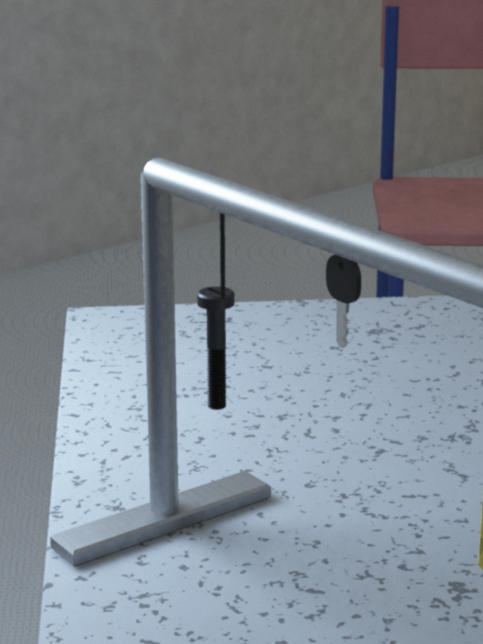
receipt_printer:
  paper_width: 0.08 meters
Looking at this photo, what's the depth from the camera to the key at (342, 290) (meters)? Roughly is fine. ~0.72 meters
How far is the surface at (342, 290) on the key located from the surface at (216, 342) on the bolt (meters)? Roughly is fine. ~0.13 meters
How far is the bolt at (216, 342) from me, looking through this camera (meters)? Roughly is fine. ~0.82 meters
